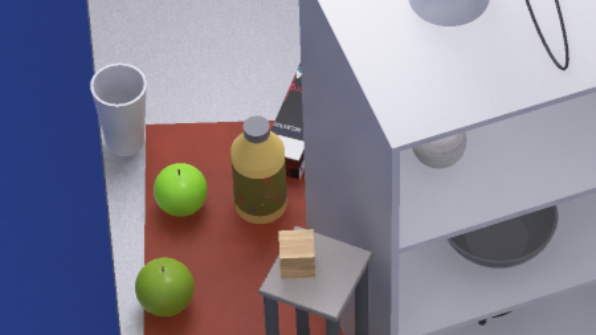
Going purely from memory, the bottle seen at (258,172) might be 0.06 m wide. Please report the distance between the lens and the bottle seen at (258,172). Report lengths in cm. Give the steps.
Physical span ≈ 6.0 cm
Edges: (232, 171), (285, 167)
Span in pixels = √((285 - 232)² + (171 - 167)²) = 53 px
Focal length ≈ 2790 px
Depth = focal length · physical span / span in pixels = 2790 · 6.0 / 53 = 315.8 cm
